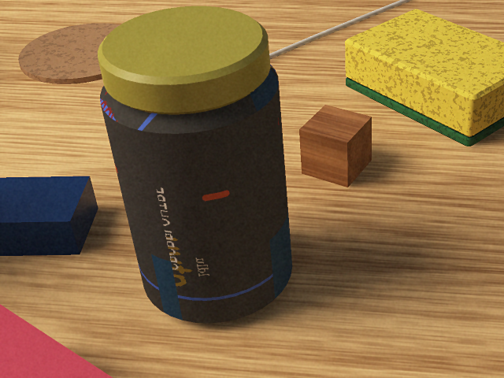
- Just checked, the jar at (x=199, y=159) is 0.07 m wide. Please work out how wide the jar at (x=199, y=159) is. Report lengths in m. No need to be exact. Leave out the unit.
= 0.07
